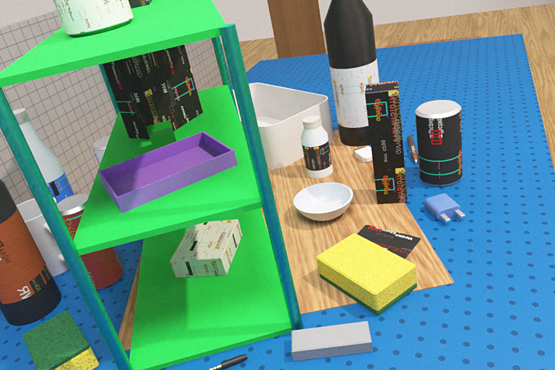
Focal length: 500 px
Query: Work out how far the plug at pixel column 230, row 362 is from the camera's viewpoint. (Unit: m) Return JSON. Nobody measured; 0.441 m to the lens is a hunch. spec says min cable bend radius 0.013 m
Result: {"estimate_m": 0.536}
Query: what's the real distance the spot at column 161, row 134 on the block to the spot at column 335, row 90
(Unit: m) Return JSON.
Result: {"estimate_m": 0.412}
